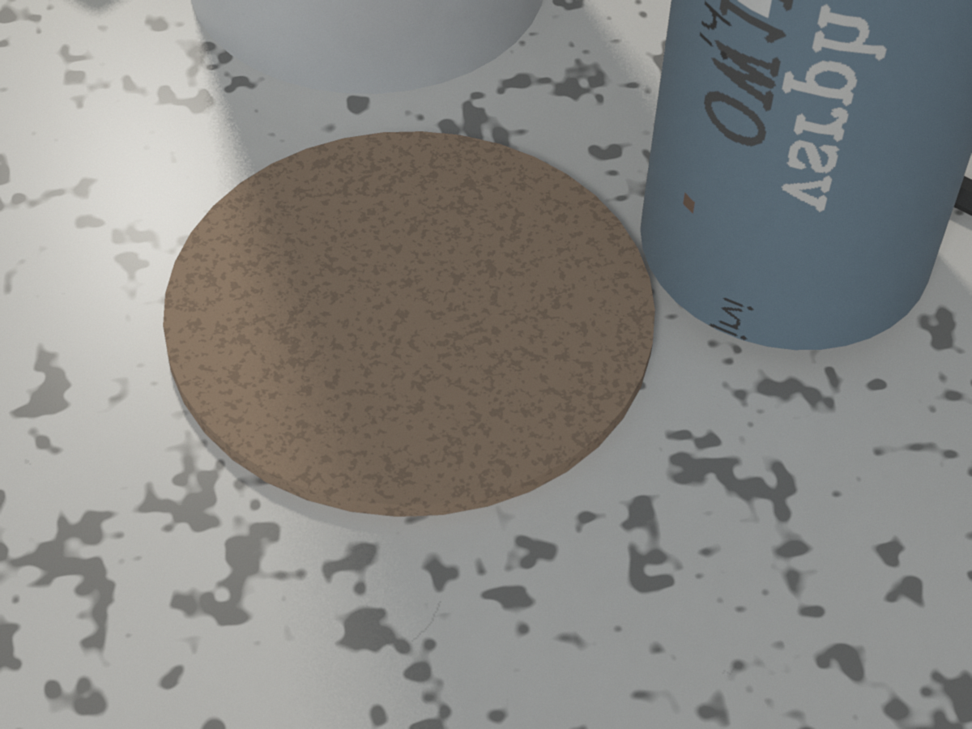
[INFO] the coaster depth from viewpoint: 355 millimetres
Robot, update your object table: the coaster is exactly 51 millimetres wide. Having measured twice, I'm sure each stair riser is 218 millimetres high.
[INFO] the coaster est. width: 51 millimetres
